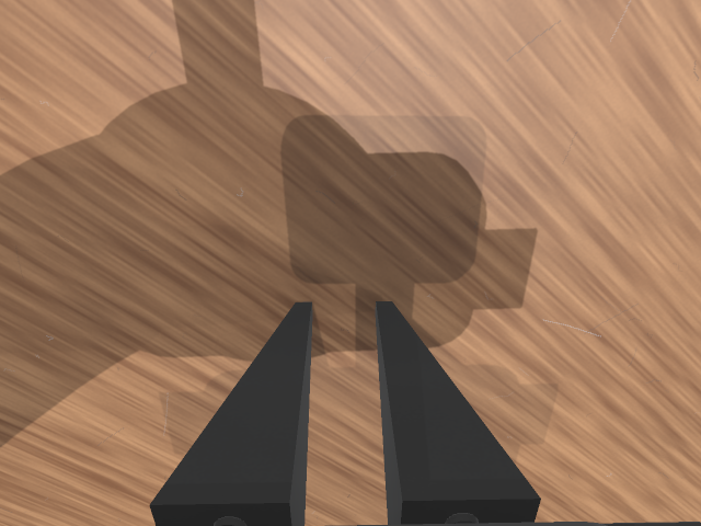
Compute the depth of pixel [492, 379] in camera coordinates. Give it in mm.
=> approx. 181 mm
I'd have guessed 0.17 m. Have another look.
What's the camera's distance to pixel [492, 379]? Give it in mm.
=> approx. 181 mm
